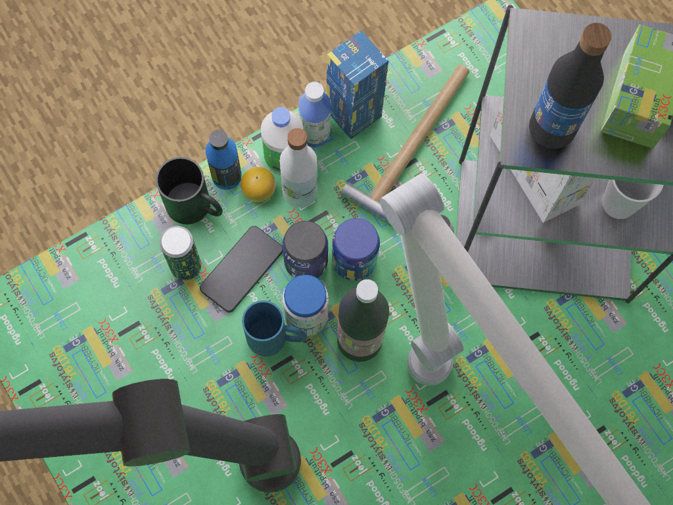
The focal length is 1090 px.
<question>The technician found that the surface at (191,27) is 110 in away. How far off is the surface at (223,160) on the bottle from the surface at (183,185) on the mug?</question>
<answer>5.3 in.</answer>
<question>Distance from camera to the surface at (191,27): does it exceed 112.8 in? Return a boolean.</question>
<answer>False</answer>
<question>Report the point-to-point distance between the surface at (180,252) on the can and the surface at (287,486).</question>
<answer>15.4 in.</answer>
